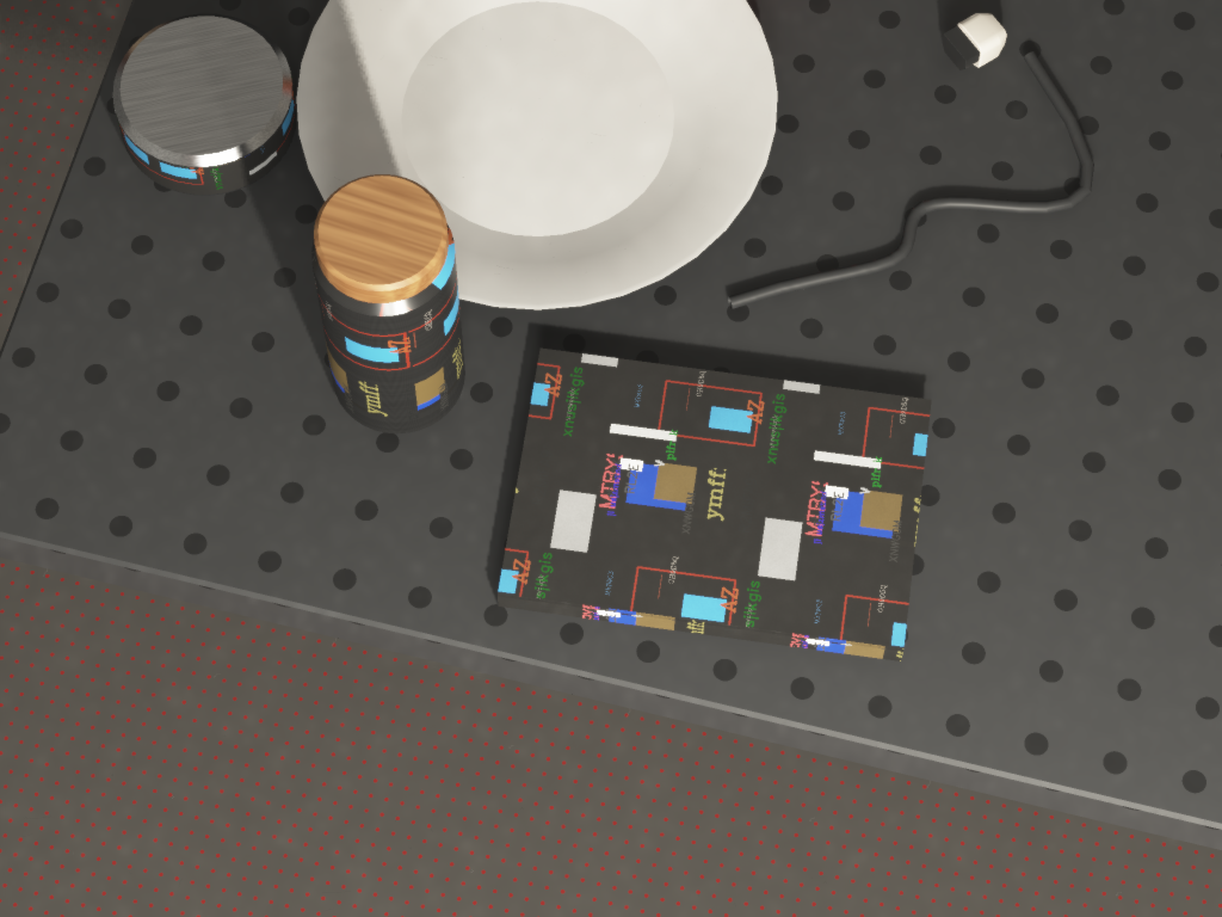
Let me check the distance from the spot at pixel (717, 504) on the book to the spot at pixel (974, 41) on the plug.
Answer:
Approximately 0.27 m.
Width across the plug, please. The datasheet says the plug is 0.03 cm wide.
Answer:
Roughly 0.03 m. The 0.03 cm figure must have the wrong number or unit.
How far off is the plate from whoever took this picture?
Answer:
I'd estimate 1.47 m.
